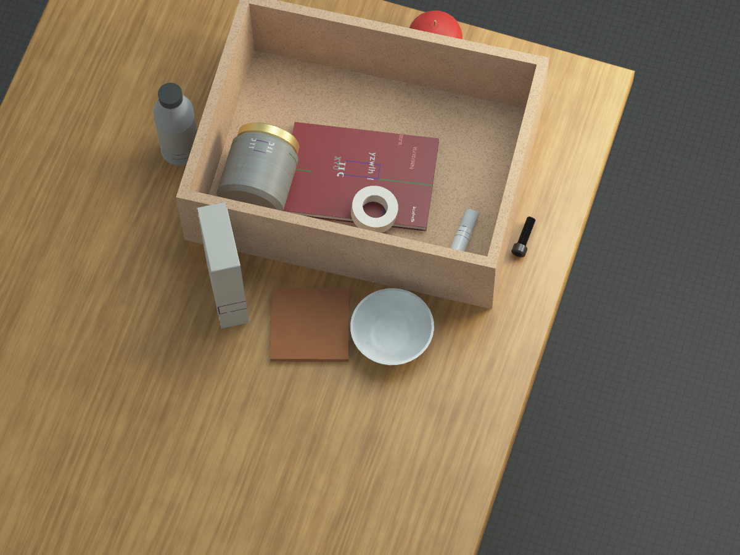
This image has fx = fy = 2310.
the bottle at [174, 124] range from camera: 2.87 m
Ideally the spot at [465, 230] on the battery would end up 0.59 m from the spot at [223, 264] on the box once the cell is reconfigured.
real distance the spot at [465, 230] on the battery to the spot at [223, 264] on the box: 0.35 m
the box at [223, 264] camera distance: 2.72 m
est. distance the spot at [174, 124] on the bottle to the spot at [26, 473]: 0.47 m
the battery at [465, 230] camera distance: 2.9 m
